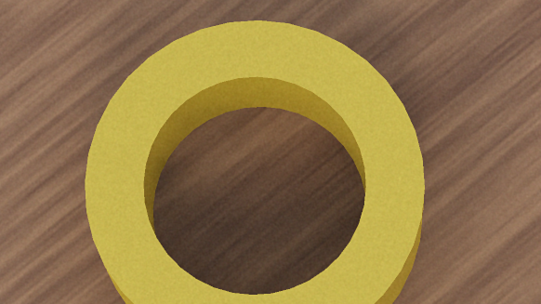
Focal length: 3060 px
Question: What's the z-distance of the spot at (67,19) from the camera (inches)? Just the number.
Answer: 18.4

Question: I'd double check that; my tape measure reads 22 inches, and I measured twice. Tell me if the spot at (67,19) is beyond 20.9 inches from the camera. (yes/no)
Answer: yes

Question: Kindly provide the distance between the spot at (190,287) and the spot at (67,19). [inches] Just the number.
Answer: 2.5

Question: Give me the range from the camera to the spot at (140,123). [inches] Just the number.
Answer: 20.9

